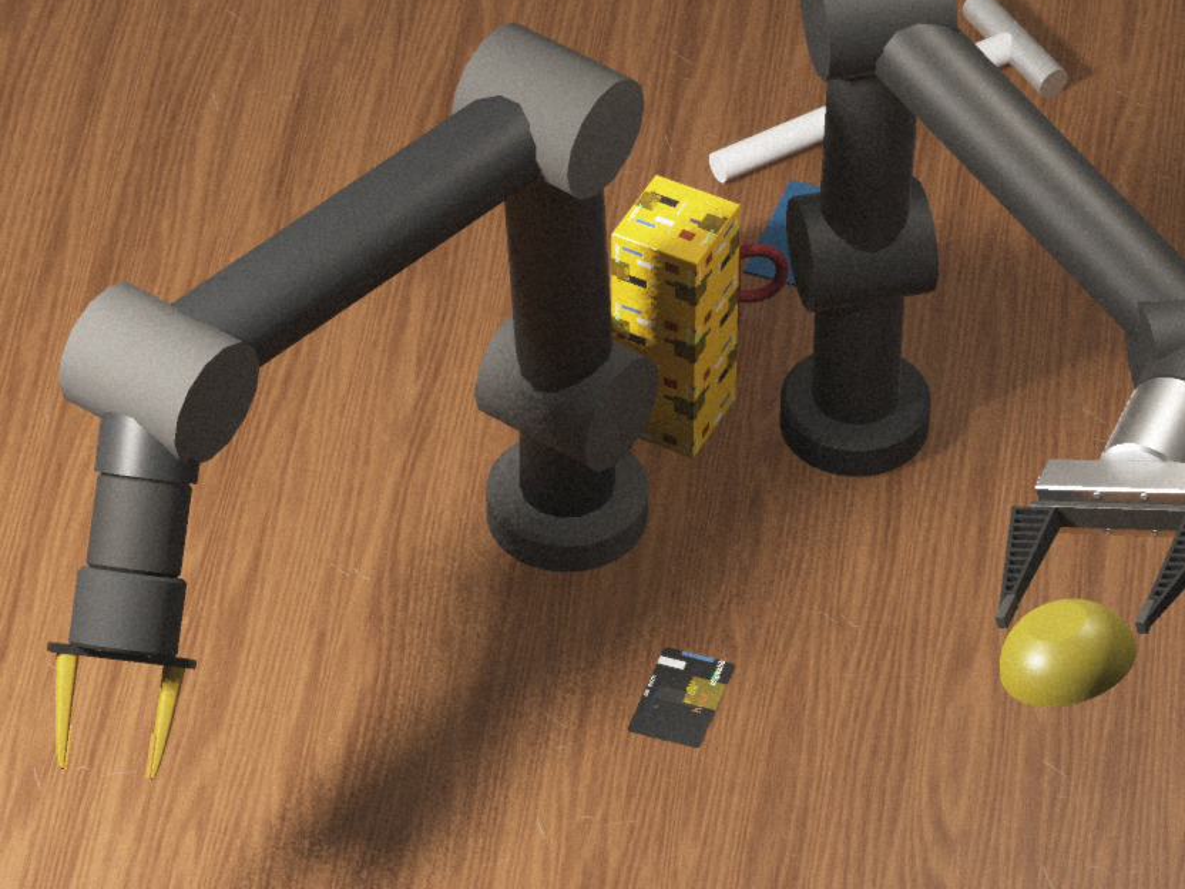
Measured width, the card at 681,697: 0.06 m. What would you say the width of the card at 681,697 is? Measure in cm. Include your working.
Physical span = 6.0 cm (from the question)
No estimate is needed, so the answer is 6.0 cm.
